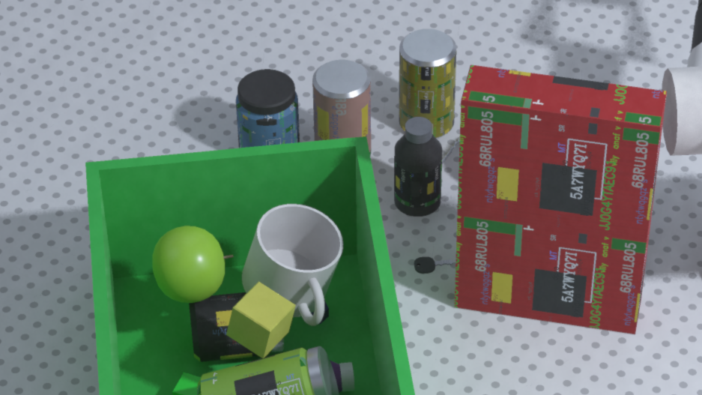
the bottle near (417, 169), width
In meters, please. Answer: 0.05 m
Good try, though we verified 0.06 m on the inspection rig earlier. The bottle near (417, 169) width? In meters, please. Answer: 0.06 m
